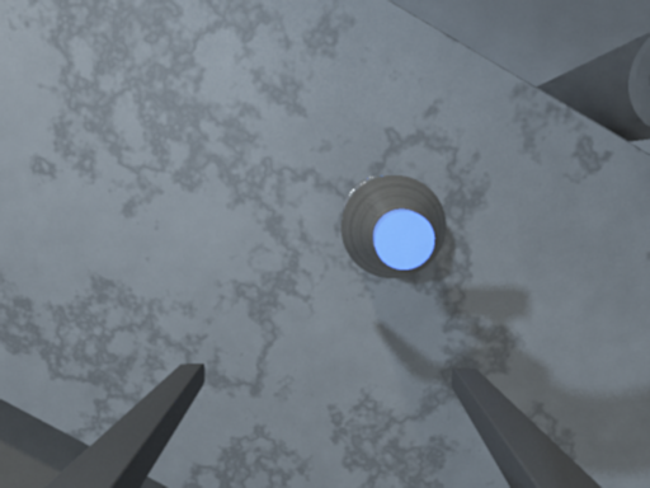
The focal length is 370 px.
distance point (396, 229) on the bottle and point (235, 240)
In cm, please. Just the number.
21.1
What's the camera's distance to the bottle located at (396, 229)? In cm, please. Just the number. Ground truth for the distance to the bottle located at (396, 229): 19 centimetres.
19
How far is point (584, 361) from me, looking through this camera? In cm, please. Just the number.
36.3
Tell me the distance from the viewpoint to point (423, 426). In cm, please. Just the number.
38.6
